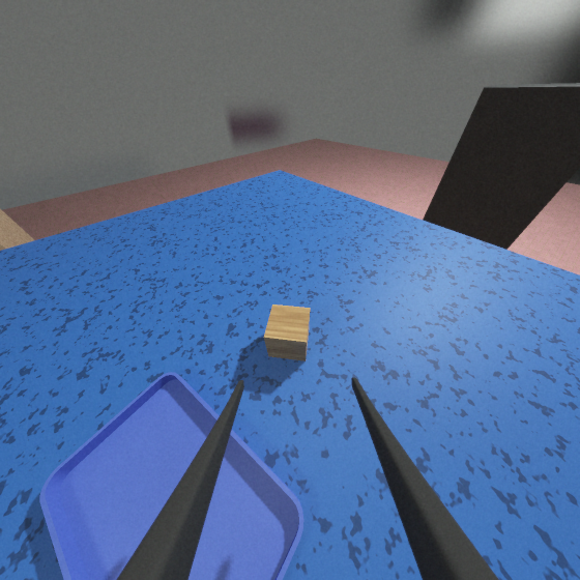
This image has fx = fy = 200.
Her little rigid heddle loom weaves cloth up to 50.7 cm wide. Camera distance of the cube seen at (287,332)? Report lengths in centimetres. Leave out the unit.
19.7

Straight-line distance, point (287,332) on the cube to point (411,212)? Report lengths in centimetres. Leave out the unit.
259.9

